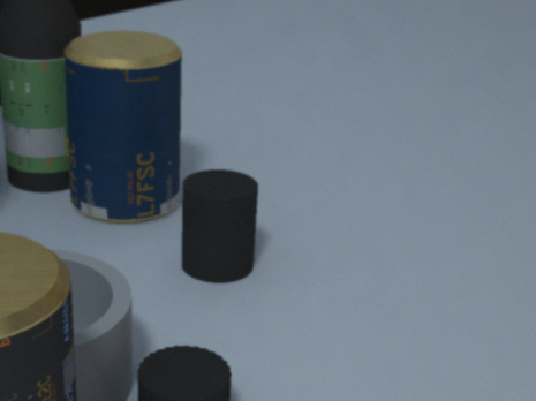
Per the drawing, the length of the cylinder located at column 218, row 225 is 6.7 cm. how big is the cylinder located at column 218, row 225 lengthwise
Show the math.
True size = 6.7 cm (given)
So the length is 6.7 cm.
